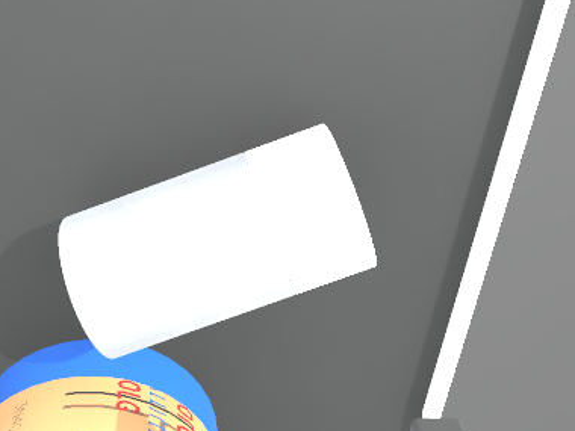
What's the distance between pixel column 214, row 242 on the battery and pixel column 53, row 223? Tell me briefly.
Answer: Roughly 0.049 m.
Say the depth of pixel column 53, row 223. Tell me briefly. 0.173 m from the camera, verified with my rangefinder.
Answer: Depth: 0.173 m.
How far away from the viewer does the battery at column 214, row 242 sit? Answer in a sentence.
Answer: That's 0.146 m.
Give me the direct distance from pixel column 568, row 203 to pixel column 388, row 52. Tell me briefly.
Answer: 0.058 m
